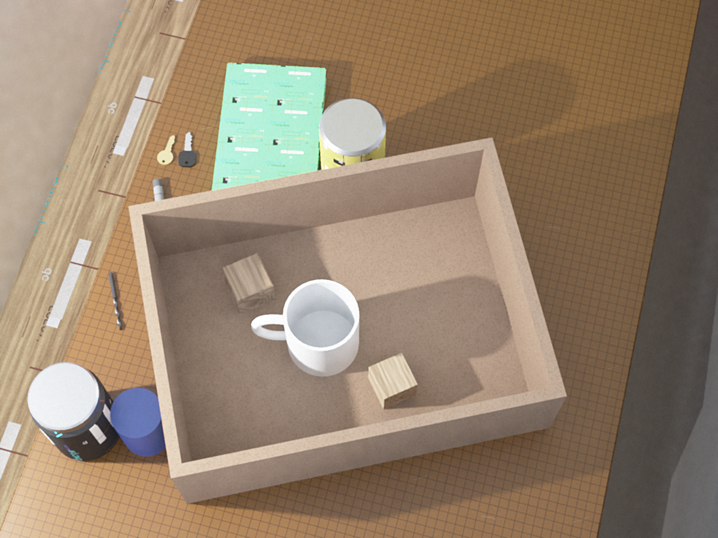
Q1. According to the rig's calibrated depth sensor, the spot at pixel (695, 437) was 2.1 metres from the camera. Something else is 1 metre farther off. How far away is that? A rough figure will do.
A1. 3.1 metres

